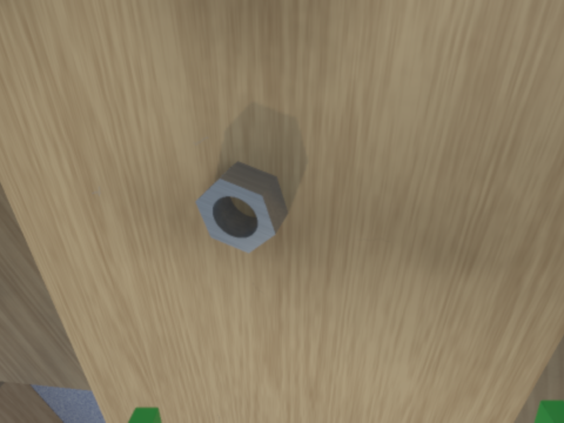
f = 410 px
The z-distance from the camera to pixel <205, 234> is 20.9 centimetres.
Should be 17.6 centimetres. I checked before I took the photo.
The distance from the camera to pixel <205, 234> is 17.6 centimetres.
